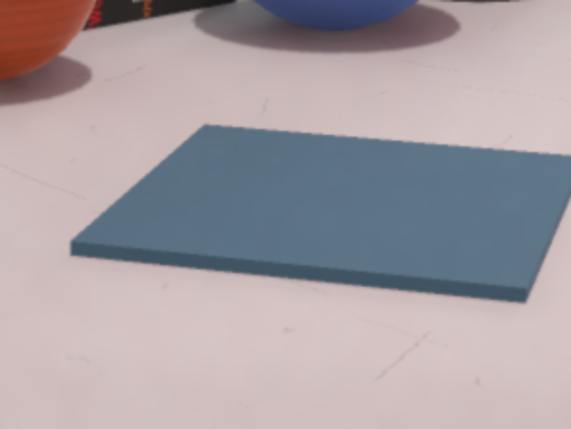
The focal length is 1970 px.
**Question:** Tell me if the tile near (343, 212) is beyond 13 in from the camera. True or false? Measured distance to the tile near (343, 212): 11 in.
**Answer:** False.

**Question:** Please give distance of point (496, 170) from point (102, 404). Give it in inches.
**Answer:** About 4 in.

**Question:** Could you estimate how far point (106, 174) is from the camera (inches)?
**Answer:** About 12 in.

